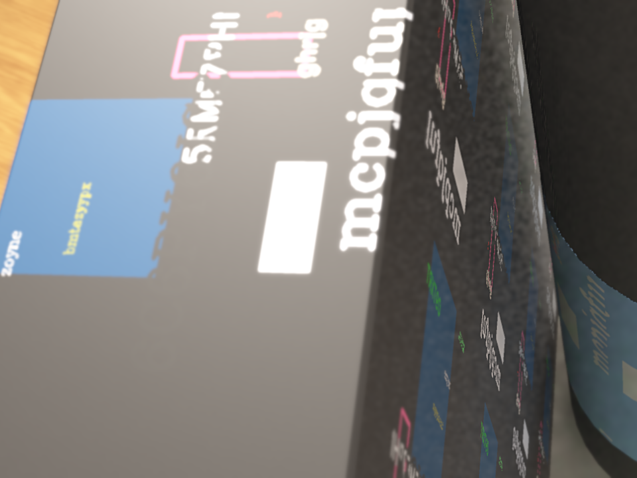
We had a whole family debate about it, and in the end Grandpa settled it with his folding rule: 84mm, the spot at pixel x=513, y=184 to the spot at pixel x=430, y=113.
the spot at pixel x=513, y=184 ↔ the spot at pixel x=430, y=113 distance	84mm.
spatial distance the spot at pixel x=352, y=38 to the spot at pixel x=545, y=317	175mm.
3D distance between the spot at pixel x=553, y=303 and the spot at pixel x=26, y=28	955mm.
